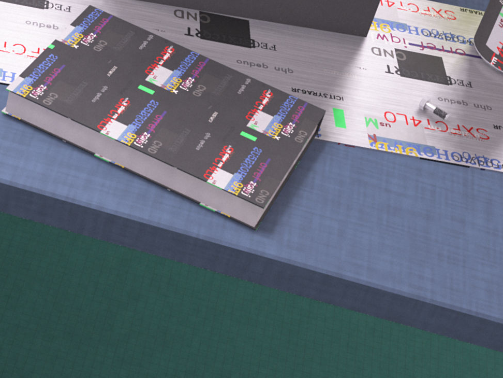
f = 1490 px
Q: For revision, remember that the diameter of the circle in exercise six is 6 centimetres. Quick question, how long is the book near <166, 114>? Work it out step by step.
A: Distance: about 102.6 cm
Opposite edges: (40, 54), (292, 171)
Size in pixels = sqrt((292 - 40)^2 + (171 - 54)^2) = 278 px
Physical size = distance * size in pixels / focal length = 102.6 * 278 / 1490 = 19.1 cm
